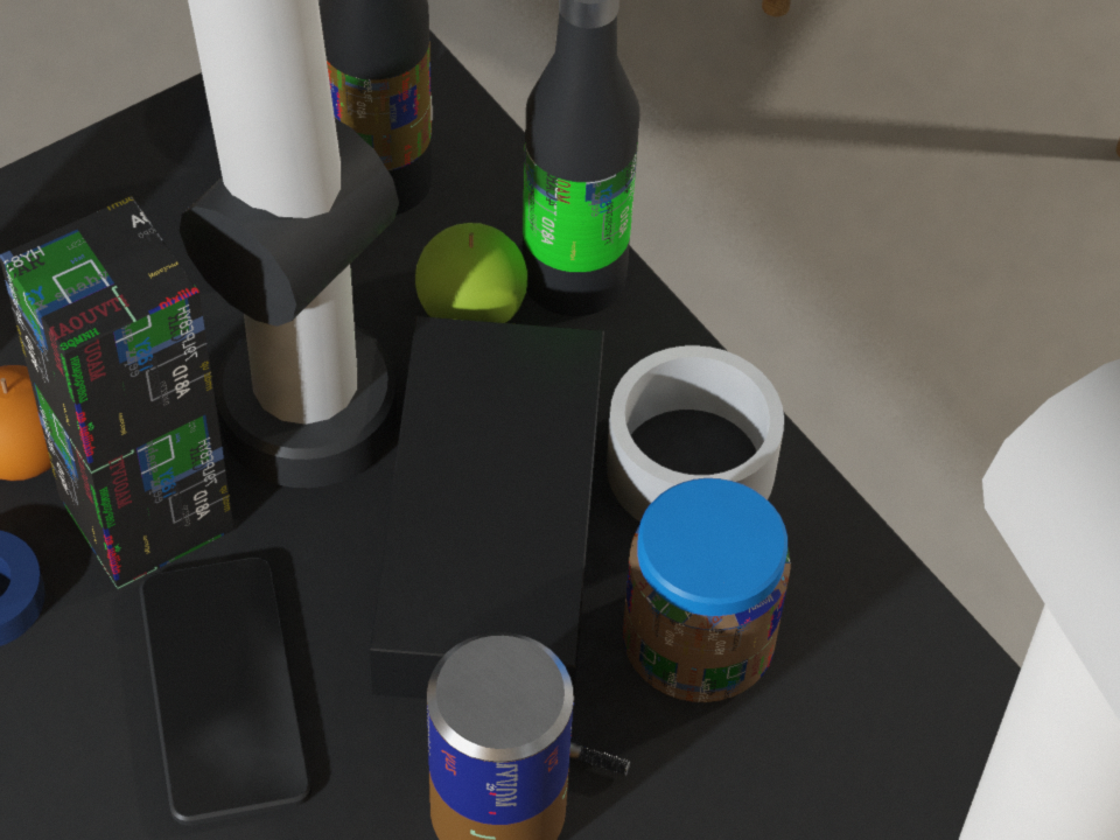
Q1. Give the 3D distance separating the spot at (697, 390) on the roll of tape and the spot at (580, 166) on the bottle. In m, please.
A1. 0.143 meters.

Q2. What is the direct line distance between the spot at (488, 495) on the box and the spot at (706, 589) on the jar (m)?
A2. 0.145 meters.

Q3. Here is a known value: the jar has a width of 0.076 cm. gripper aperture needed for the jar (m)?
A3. Roughly 0.076 meters. The 0.076 cm figure must have the wrong number or unit.

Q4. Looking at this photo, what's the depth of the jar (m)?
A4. 1.168 meters.

